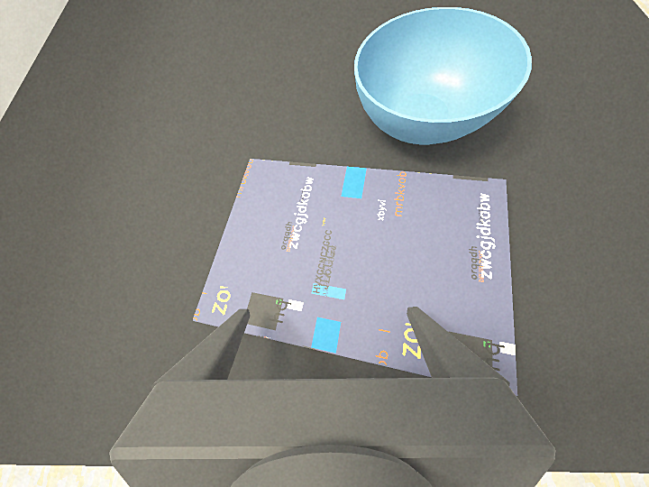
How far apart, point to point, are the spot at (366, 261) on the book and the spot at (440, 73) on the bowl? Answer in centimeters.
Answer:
22.8 cm
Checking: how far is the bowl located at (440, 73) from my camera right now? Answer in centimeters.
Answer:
24.8 cm
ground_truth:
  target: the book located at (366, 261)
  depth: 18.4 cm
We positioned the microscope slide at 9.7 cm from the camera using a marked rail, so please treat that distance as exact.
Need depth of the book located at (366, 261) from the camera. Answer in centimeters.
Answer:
18.4 cm
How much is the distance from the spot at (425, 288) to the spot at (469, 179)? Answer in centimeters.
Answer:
10.3 cm
